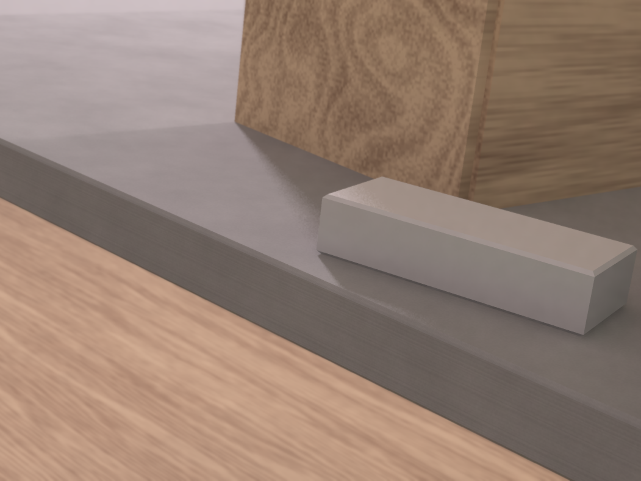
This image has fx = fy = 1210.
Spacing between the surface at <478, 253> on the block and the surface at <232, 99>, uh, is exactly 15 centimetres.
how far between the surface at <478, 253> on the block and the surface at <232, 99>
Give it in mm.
150 mm
